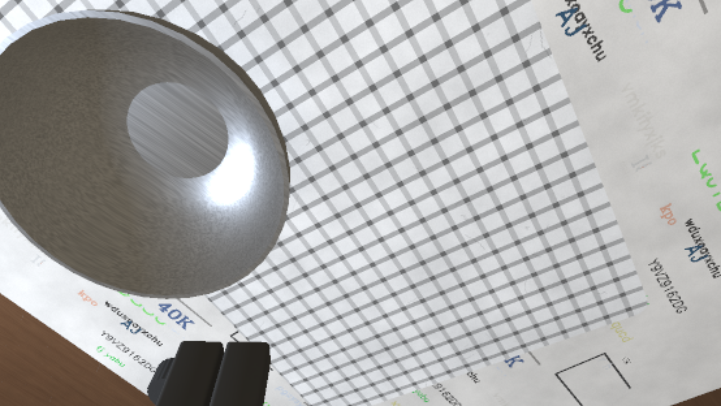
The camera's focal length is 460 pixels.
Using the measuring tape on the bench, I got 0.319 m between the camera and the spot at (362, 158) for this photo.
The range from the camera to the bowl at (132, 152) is 0.313 m.
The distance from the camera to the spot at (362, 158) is 0.319 m.
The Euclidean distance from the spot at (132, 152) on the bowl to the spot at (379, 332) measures 0.247 m.
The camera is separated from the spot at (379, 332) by 0.402 m.
